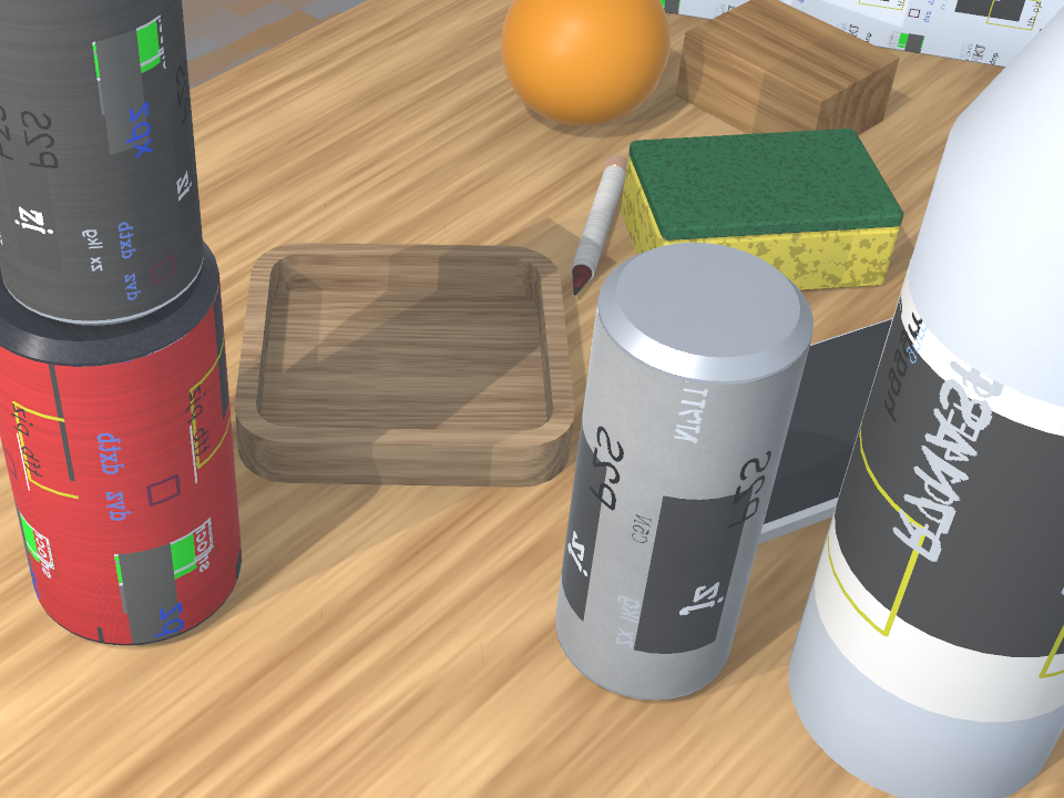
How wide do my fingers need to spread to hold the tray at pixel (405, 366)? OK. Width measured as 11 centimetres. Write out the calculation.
True span = 11.0 cm (your figure)
No estimate is needed, so the answer is 11.0 cm.
